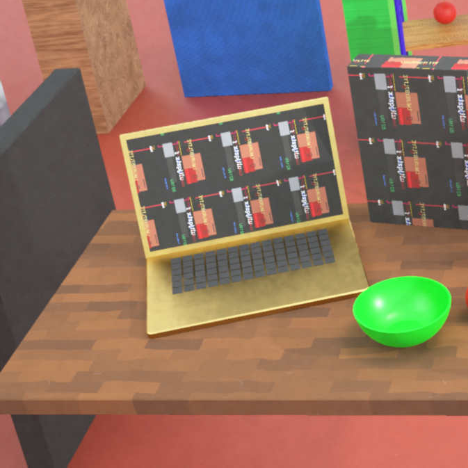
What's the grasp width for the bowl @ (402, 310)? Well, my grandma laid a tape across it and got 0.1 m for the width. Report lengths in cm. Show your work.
Actual size ≈ 10.0 cm (your figure)
So the width is 10.0 cm.
